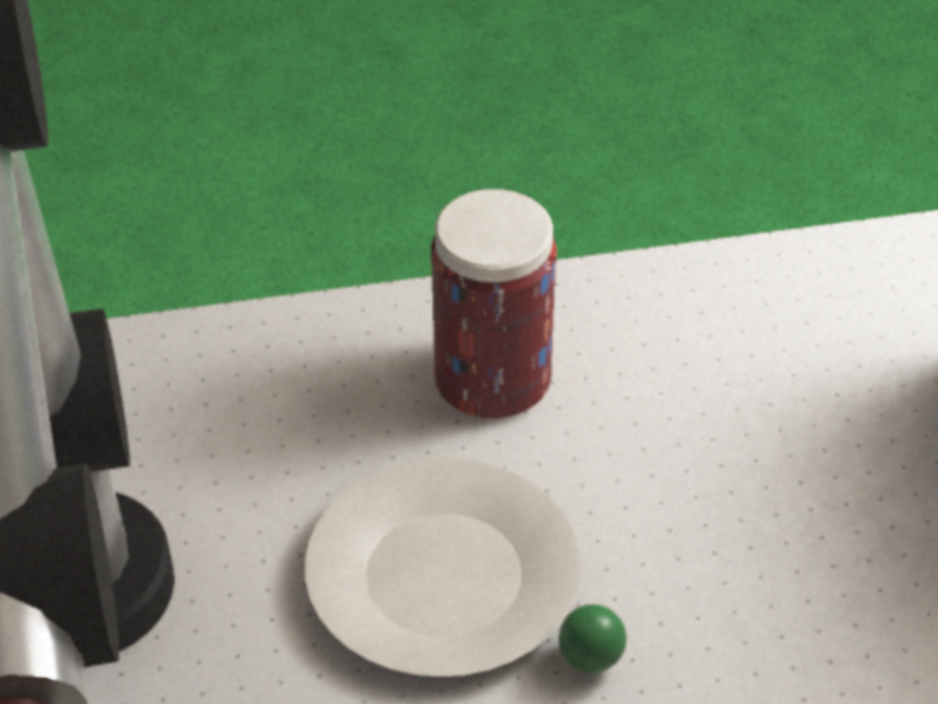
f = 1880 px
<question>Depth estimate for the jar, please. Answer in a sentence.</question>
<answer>The range from the camera to the jar is 4 feet.</answer>
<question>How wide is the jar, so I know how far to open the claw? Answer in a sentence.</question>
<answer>For the jar, the width is 0.3 feet.</answer>
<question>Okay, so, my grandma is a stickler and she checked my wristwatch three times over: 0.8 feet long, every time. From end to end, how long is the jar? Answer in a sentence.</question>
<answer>The overall length of the jar works out to 0.5 feet.</answer>
